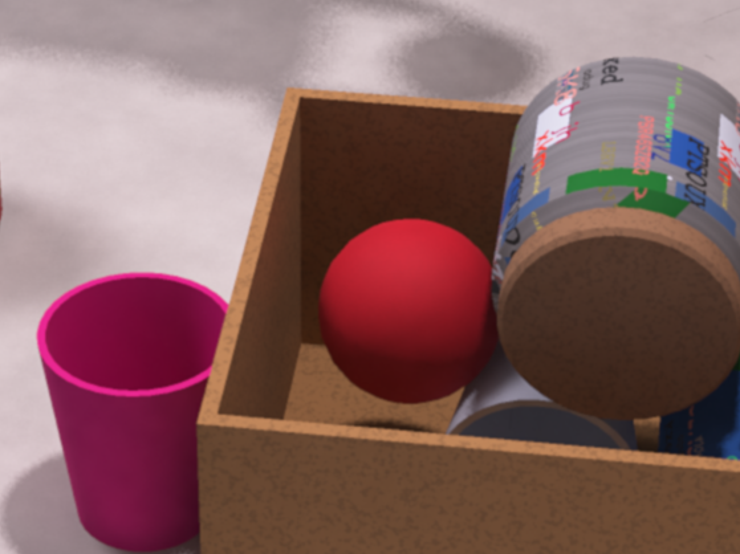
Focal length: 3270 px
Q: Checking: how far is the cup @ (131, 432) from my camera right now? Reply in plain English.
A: That's 1152 millimetres.
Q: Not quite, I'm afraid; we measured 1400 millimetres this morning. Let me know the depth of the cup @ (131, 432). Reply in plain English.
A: The depth is 1400 millimetres.
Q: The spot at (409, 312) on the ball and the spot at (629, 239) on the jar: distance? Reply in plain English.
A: 127 millimetres
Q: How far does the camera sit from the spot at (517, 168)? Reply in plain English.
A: It's 1382 millimetres away.
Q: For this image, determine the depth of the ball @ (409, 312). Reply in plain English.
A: 1395 millimetres from the camera.
